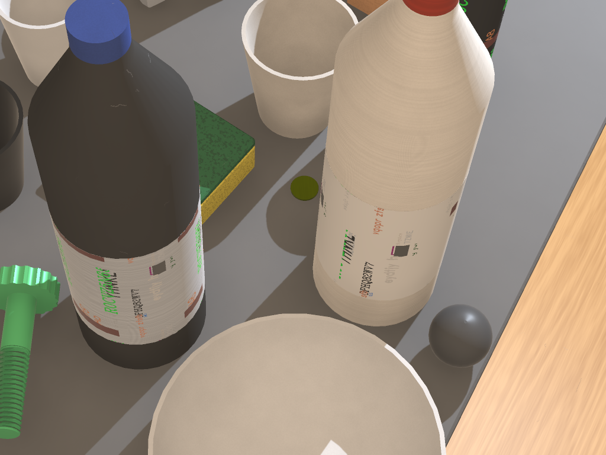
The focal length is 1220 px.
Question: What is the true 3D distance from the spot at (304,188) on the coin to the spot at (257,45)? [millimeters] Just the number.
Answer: 110

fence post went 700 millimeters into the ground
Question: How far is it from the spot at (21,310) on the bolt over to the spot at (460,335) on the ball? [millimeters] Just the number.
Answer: 290

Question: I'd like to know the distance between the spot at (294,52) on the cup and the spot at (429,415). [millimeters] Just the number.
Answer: 308

